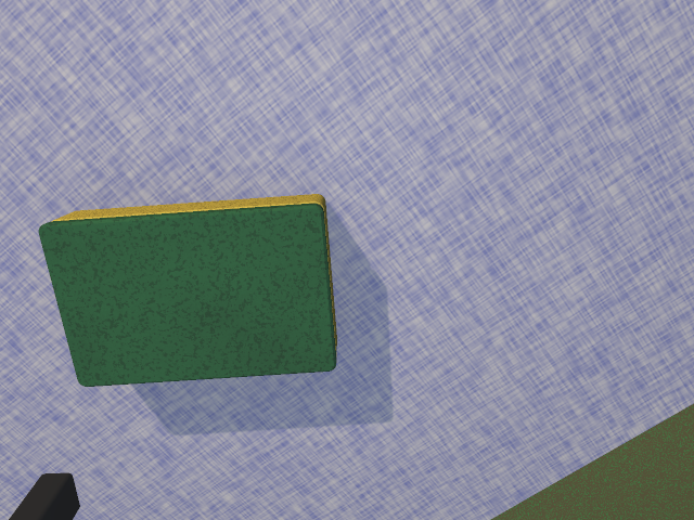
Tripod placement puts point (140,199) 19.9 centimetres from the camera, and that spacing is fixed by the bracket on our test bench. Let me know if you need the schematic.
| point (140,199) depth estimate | 19.9 centimetres. |
